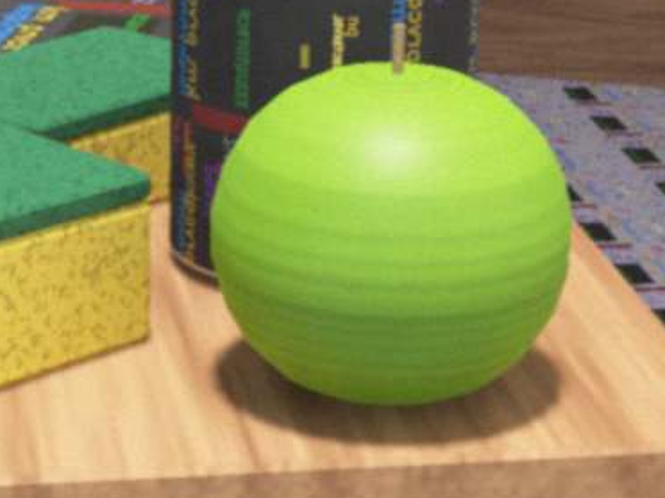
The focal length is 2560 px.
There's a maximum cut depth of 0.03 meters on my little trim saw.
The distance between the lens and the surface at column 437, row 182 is 0.509 meters.
